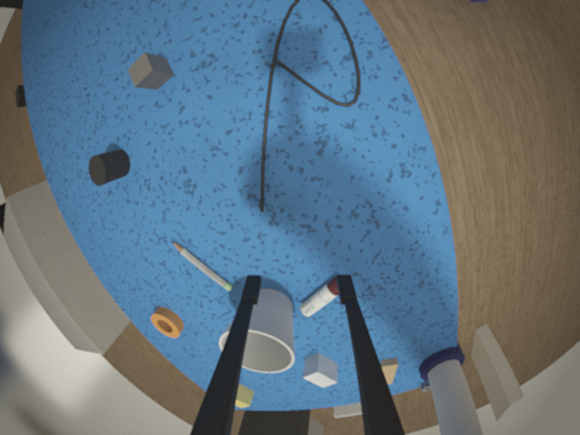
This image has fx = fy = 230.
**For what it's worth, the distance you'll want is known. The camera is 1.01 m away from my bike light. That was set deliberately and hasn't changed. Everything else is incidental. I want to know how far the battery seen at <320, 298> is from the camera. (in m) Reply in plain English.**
The battery seen at <320, 298> sits about 0.25 m away.

